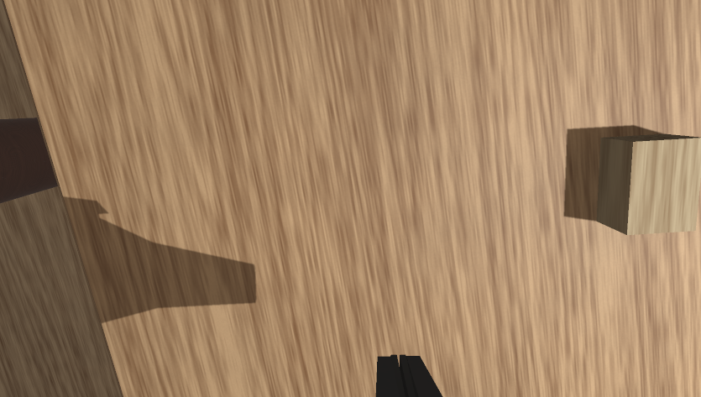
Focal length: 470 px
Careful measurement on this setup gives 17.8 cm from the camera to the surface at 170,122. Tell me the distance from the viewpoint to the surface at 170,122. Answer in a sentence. The distance from the camera to the surface at 170,122 is 17.8 cm.
